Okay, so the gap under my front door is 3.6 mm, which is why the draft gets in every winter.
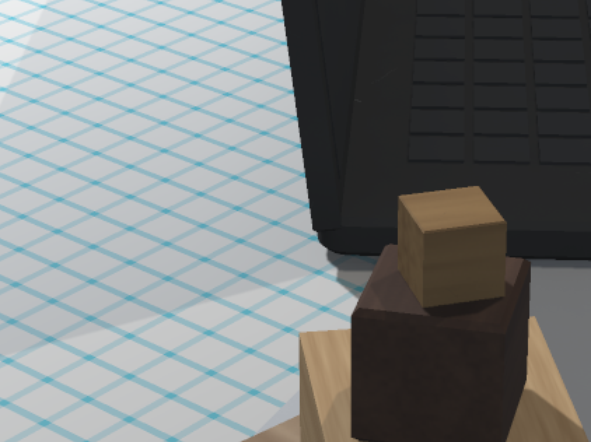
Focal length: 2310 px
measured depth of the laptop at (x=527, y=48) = 745 mm
